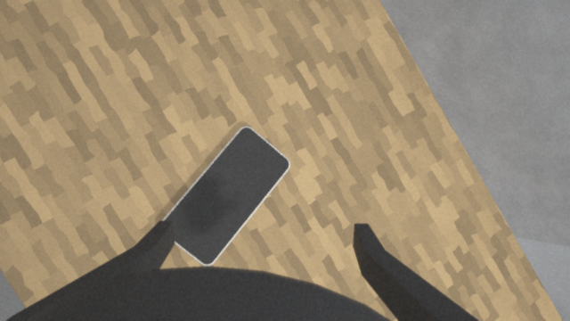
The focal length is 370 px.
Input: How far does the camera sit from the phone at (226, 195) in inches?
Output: ~15.9 inches
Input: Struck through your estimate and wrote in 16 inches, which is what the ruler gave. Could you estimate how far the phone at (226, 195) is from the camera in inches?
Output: 16 inches
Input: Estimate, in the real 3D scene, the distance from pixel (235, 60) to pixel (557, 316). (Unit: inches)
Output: ~20.7 inches
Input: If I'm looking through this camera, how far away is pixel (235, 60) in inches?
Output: ~16.8 inches
